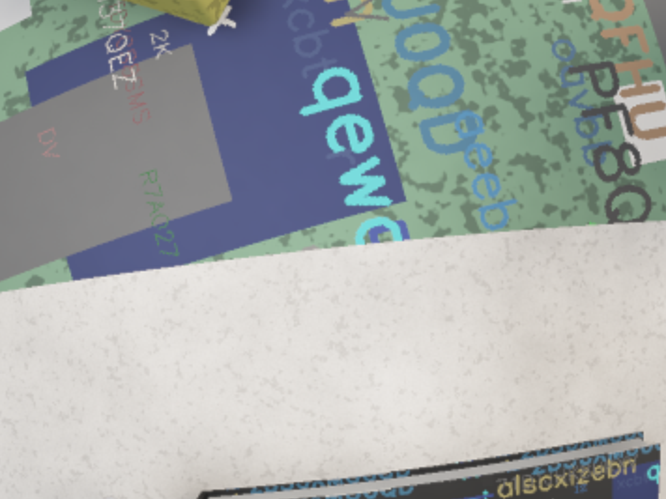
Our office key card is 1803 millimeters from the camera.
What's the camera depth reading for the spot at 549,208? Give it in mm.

approximately 168 millimeters

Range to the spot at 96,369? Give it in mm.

approximately 173 millimeters

